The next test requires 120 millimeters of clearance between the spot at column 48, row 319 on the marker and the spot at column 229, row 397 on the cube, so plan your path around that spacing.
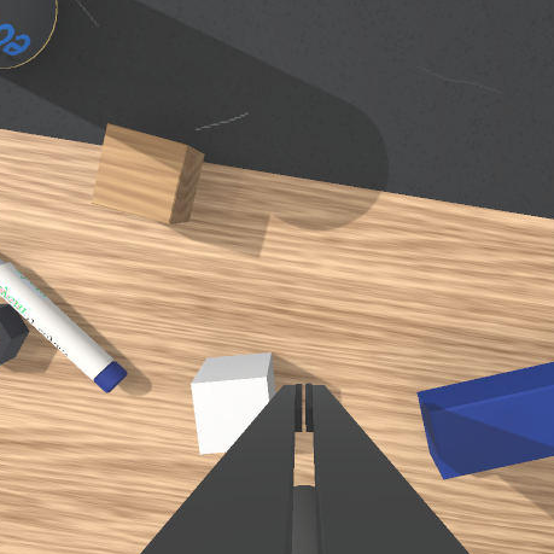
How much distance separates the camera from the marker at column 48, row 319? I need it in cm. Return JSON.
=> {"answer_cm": 20.1}
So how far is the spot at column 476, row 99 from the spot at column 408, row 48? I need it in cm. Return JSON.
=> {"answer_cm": 3.7}
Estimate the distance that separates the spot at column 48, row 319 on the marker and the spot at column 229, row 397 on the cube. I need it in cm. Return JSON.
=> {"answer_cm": 8.8}
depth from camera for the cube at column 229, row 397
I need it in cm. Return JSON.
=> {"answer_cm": 18.2}
